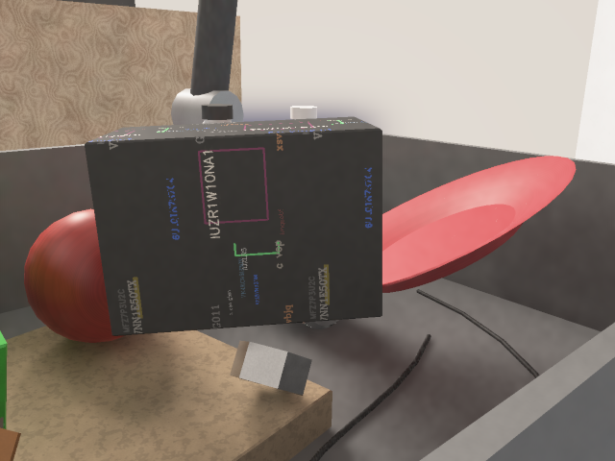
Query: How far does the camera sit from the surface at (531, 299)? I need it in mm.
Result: around 433 millimeters
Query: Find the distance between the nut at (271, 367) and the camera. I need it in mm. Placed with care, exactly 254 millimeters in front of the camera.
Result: 254 millimeters
